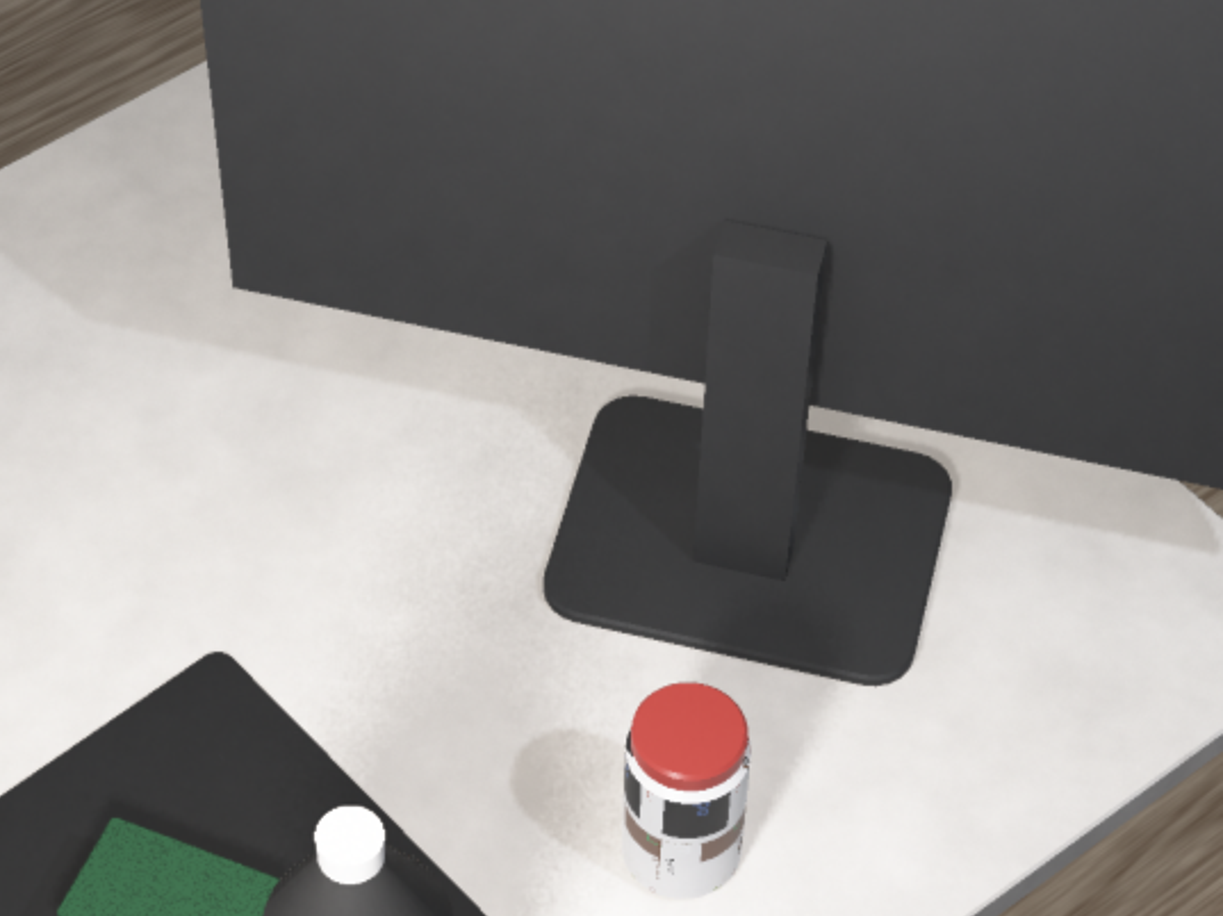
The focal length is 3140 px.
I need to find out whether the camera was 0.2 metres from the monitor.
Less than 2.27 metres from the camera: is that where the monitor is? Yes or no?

Yes.

